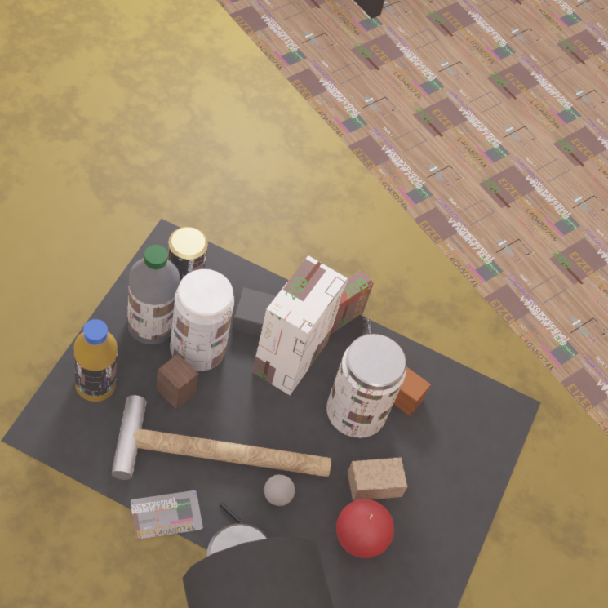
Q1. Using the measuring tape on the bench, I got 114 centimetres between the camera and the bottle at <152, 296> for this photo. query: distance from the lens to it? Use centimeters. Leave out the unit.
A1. 114

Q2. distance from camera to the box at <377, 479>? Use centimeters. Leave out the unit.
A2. 114

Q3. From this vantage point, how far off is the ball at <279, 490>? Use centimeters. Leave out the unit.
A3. 112

